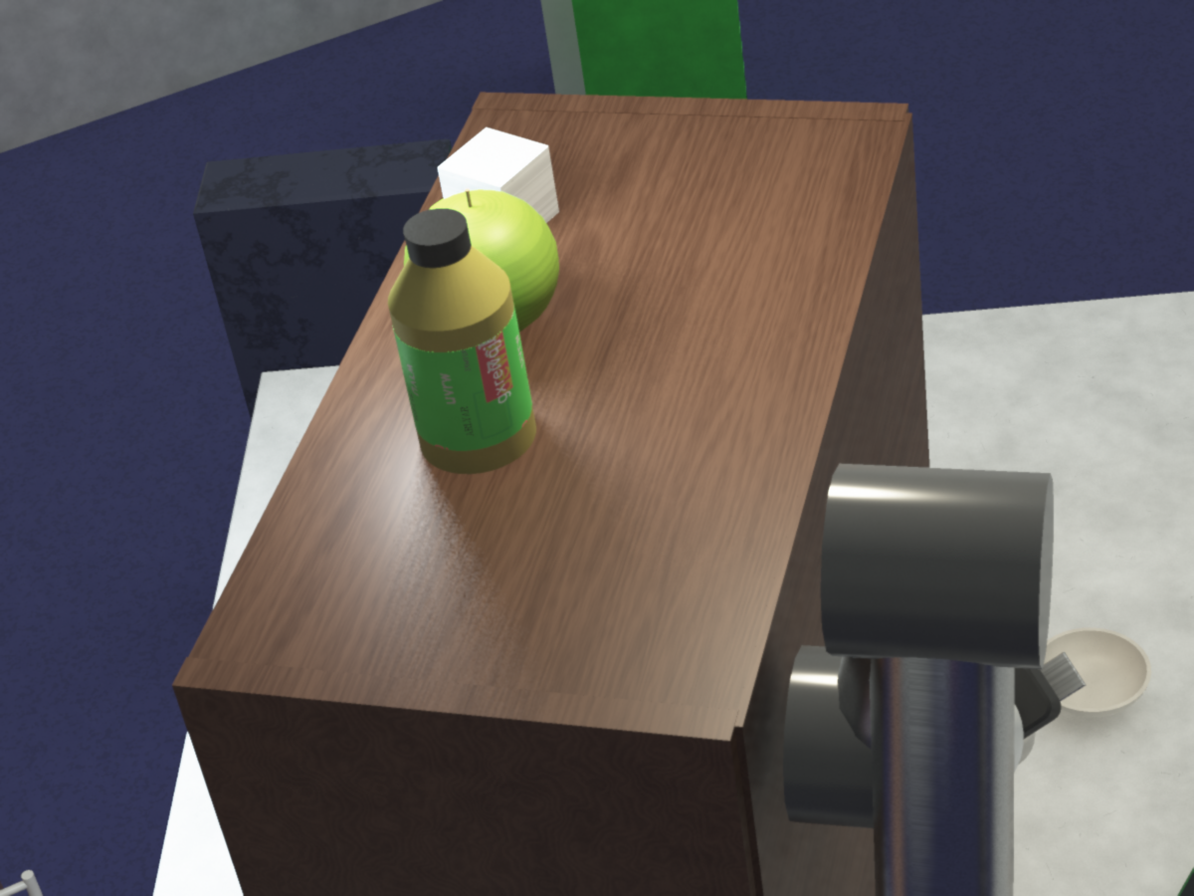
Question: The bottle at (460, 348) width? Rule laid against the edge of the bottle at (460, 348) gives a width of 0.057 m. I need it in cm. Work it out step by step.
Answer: Real size ~ 5.7 cm (given)
So the width is 5.7 cm.
